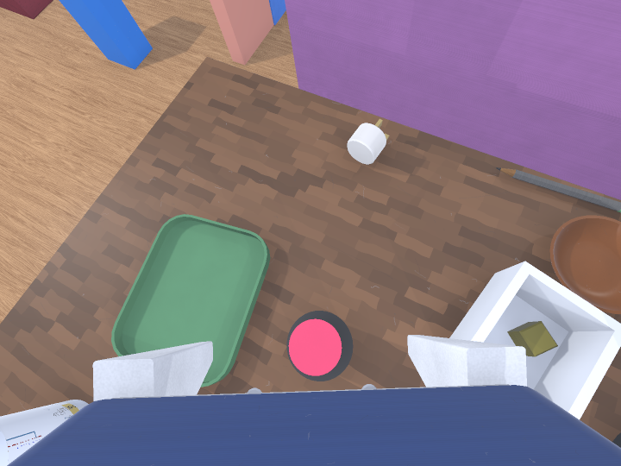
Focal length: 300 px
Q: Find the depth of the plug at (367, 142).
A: 32.7 centimetres.
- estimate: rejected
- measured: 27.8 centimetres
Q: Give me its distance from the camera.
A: 27.8 centimetres.
